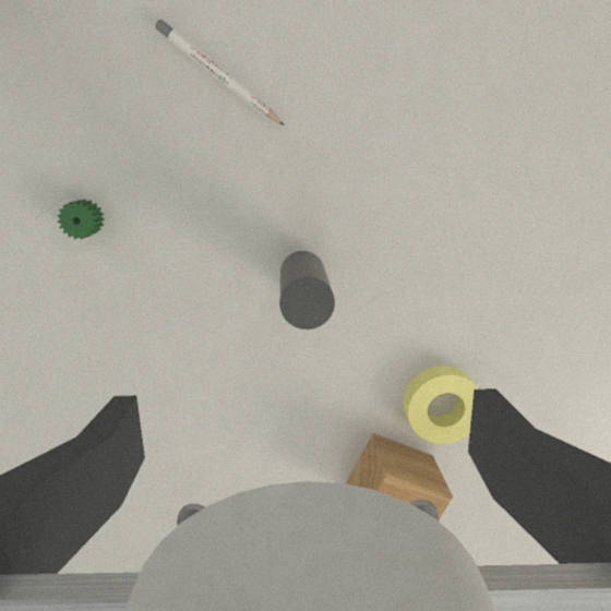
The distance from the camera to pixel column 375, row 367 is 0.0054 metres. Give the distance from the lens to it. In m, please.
It looks closer to 0.433 metres, so I'd double-check that 0.0054 metres.
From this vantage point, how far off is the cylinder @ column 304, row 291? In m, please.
0.324 metres
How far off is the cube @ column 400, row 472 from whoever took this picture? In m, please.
0.405 metres
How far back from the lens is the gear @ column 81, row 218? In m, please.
0.367 metres
